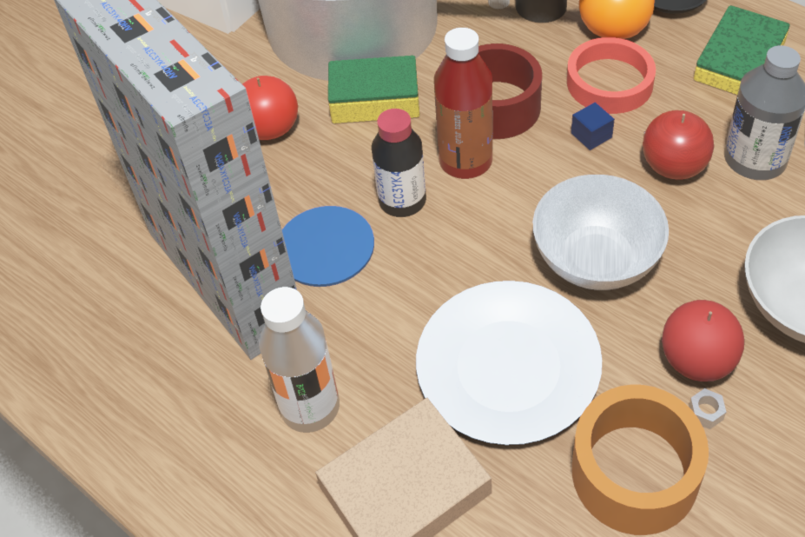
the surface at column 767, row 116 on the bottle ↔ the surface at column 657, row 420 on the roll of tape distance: 305 mm
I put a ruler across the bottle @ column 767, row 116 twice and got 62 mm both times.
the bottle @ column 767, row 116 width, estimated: 62 mm
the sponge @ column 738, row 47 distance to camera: 1097 mm
